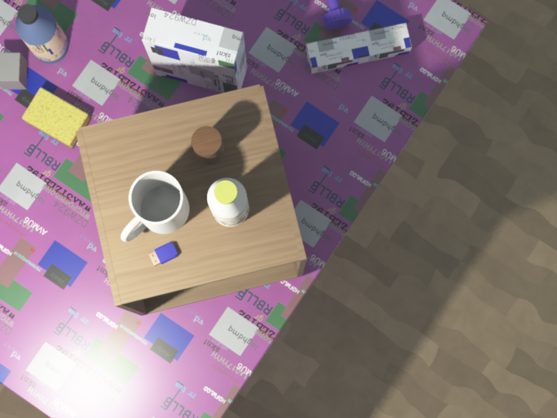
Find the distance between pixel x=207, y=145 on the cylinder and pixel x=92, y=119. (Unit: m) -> 0.45 m
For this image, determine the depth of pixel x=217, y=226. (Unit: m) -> 1.52 m
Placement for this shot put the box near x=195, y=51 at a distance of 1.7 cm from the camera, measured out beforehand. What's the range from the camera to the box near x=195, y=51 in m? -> About 1.66 m, going by the photo. Is 1.7 cm a typo?
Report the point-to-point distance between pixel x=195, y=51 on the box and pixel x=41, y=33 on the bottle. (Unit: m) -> 0.27 m
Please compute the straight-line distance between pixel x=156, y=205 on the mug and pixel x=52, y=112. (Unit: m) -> 0.39 m
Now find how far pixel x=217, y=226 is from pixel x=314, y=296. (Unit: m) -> 1.05 m
